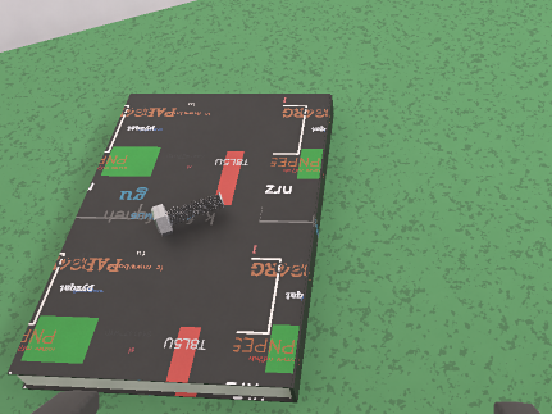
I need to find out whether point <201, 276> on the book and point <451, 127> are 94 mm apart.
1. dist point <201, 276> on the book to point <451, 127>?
Straight line: 187 mm.
